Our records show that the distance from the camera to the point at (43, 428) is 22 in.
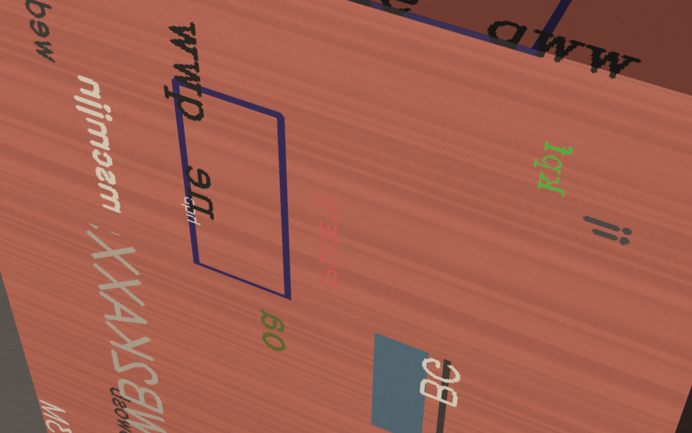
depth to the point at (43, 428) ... 22 in
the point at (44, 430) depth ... 22 in
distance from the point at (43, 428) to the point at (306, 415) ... 8.9 in
